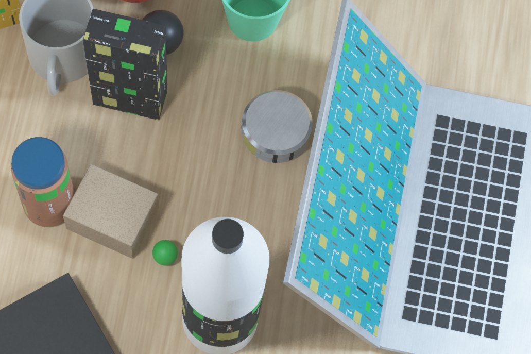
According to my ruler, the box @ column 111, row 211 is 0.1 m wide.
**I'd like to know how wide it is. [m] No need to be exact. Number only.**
0.1

